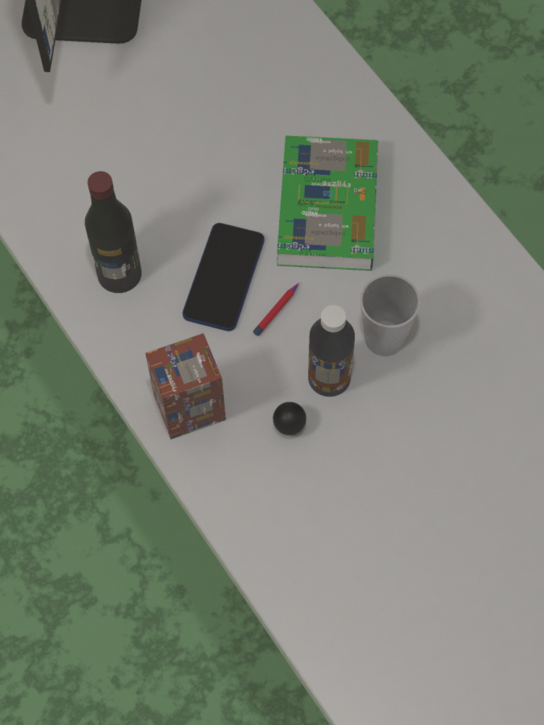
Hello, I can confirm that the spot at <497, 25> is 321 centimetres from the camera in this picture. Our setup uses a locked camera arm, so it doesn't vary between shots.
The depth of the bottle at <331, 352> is 193 centimetres.
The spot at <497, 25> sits 321 centimetres from the camera.
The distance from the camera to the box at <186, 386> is 191 centimetres.
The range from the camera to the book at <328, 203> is 215 centimetres.
